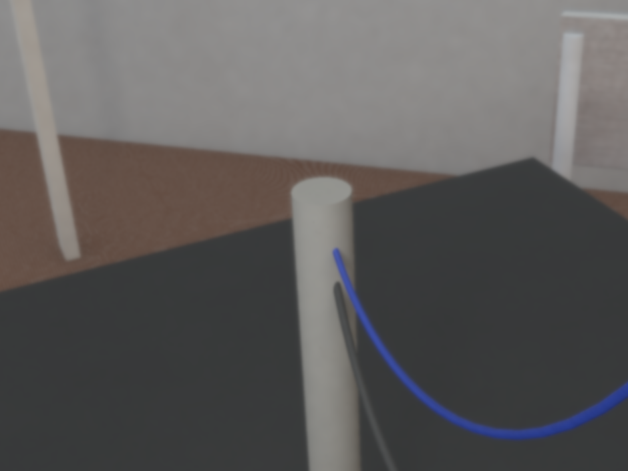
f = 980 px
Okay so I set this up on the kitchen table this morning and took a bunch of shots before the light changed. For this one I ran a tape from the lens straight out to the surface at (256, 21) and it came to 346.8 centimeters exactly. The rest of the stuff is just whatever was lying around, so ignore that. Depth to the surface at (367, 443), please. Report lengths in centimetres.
approximately 89.3 centimeters
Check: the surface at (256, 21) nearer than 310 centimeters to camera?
no
